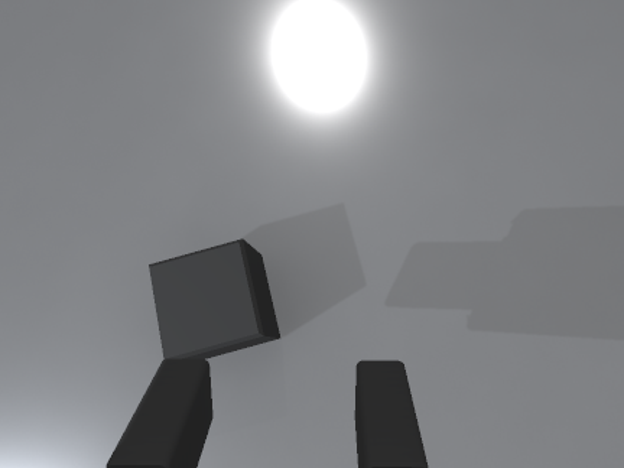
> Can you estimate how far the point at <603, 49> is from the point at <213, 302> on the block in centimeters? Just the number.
16.7
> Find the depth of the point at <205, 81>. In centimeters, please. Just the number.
20.2
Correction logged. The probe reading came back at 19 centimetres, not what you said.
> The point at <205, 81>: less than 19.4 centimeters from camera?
yes
